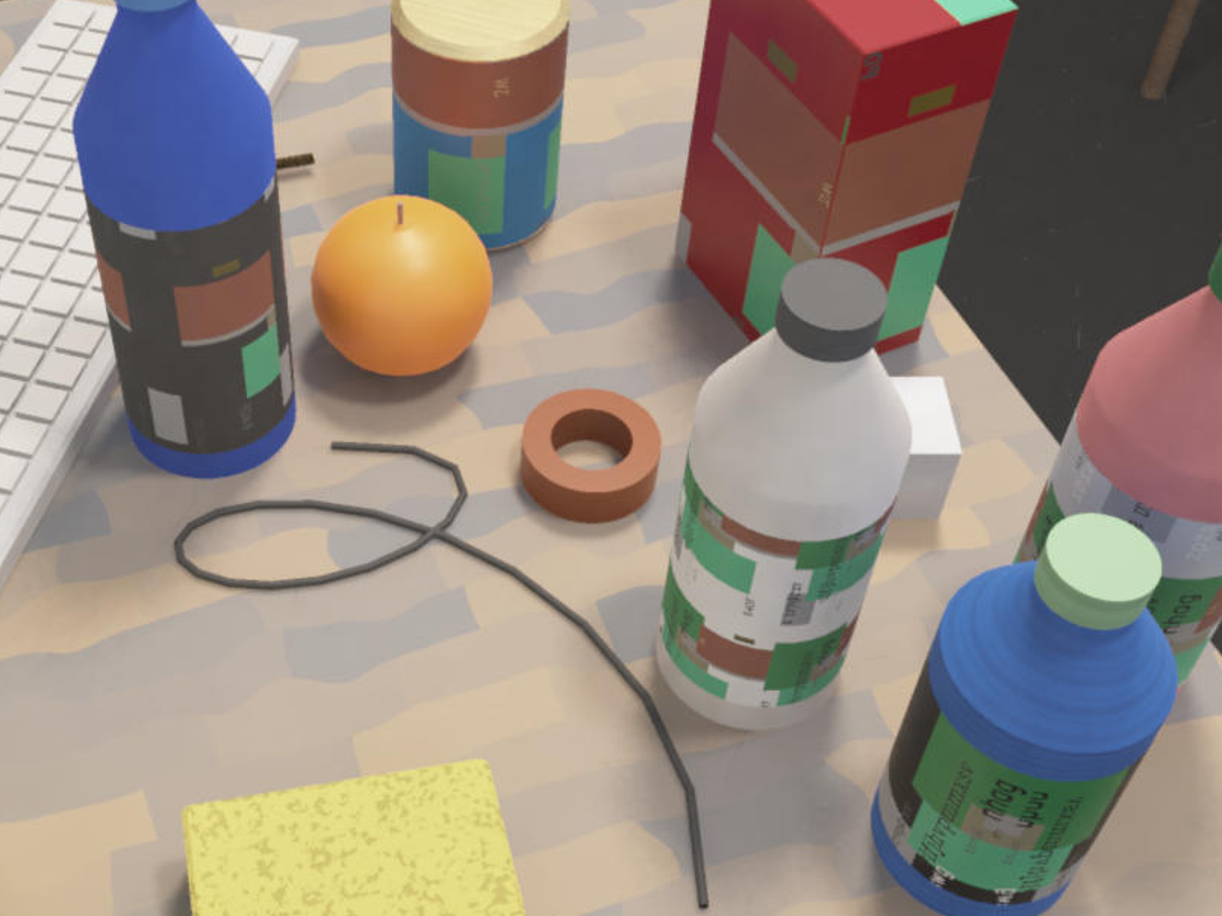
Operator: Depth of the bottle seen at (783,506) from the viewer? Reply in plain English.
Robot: Around 52 centimeters.
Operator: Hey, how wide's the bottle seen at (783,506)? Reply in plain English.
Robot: About 6 centimeters.
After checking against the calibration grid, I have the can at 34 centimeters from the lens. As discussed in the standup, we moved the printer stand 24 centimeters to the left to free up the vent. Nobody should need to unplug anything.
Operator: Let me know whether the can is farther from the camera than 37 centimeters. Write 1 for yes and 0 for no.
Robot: 0
